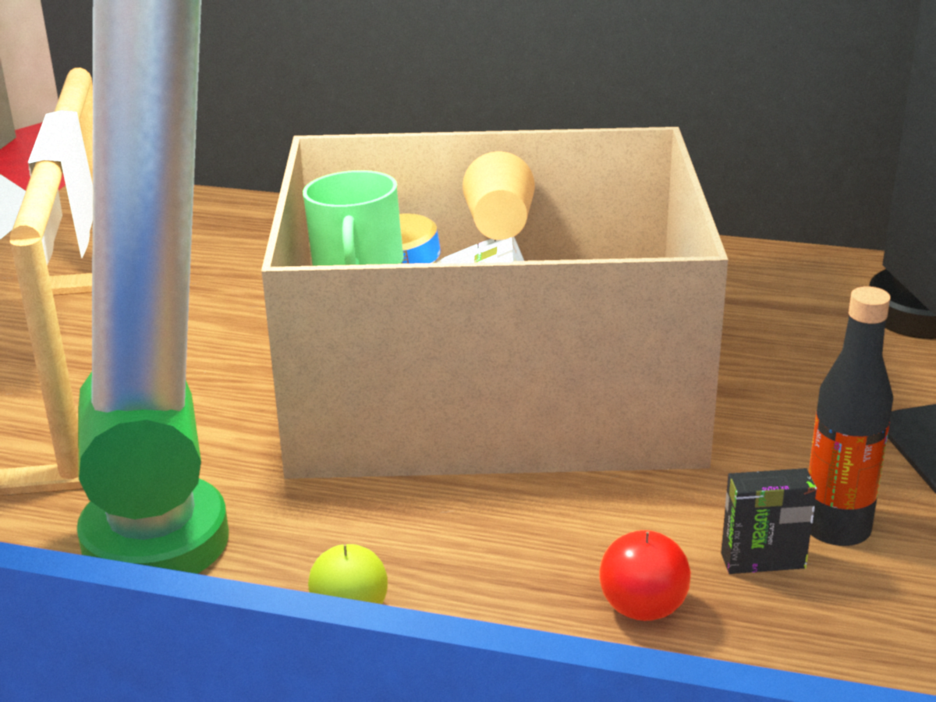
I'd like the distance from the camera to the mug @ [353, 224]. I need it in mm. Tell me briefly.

Roughly 1307 millimeters from the viewpoint.

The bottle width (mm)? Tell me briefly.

Probably around 59 millimeters.

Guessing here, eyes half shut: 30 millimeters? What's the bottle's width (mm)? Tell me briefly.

Close to 59 millimeters.

